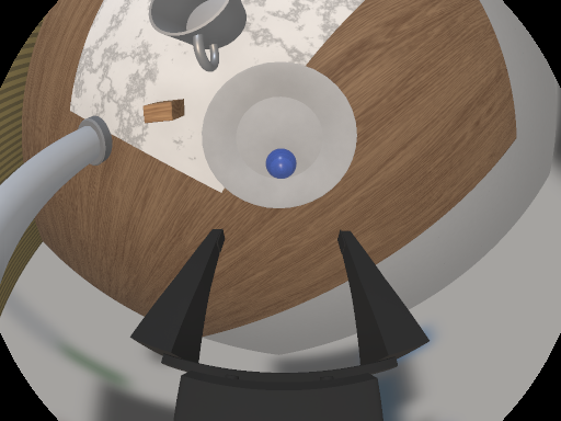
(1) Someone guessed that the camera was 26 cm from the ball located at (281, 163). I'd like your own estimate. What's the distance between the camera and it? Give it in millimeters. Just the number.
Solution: 220
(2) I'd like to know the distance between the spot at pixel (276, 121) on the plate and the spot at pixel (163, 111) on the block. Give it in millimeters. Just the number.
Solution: 143
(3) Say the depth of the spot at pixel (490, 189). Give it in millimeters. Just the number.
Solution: 1241
